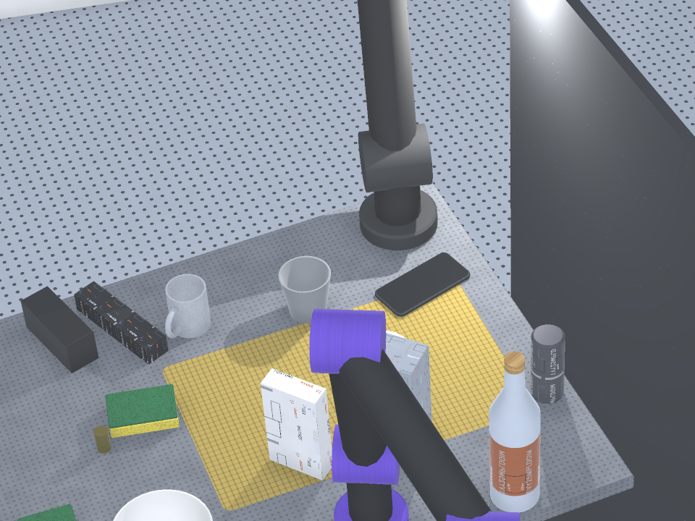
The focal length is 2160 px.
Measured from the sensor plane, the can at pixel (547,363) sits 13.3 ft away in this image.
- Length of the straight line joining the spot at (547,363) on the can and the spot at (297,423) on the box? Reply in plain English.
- Straight-line distance, the spot at (547,363) on the can to the spot at (297,423) on the box: 1.6 ft.
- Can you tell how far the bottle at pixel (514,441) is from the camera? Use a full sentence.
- The depth of the bottle at pixel (514,441) is 12.5 ft.
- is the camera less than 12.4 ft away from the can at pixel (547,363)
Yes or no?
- no
